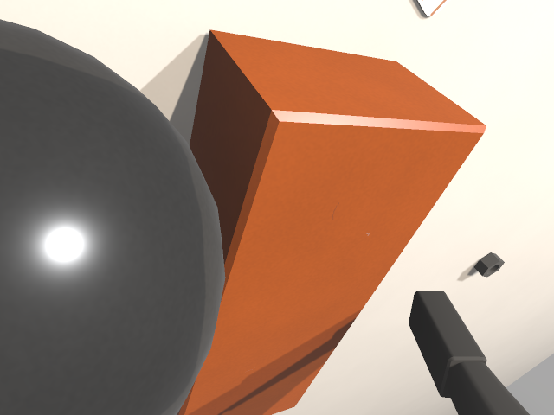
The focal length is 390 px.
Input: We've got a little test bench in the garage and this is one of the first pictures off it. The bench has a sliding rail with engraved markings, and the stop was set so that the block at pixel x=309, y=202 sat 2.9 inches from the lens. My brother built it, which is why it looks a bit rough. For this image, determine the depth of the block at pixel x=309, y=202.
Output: 2.9 inches
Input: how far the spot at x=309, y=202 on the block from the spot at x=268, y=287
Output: Around 1 inch
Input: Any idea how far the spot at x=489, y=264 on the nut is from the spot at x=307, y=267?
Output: Around 6.9 inches
